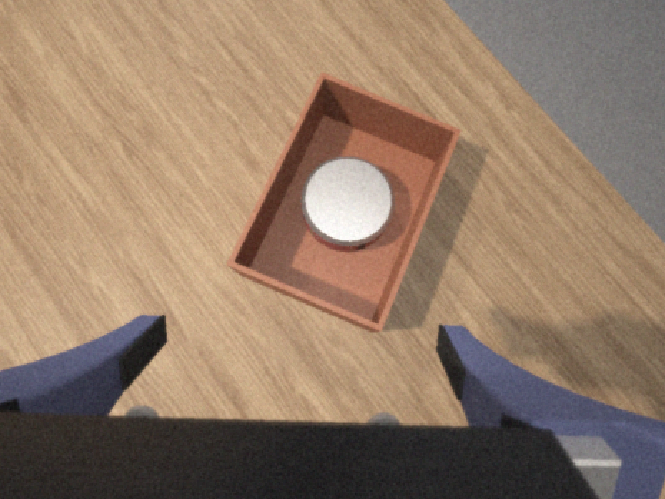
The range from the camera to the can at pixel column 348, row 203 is 0.375 meters.
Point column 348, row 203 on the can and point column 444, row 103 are 0.166 meters apart.
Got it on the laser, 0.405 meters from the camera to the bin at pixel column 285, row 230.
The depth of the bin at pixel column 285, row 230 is 0.405 meters.
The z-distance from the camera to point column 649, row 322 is 0.399 meters.
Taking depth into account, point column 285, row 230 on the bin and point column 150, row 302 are 0.139 meters apart.
